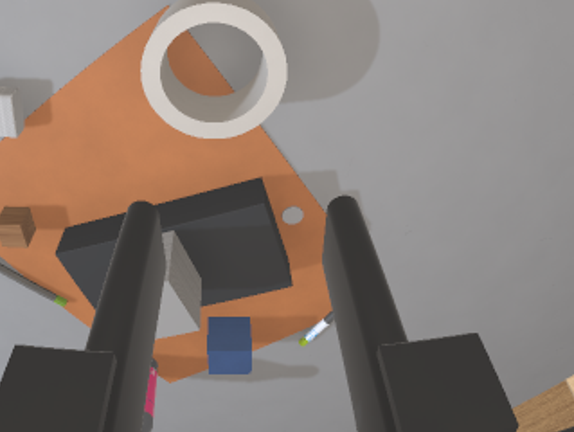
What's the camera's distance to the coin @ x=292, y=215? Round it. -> That's 46 cm.
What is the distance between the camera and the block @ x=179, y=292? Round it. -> The camera is 37 cm from the block @ x=179, y=292.
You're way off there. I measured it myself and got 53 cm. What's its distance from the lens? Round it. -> 53 cm.
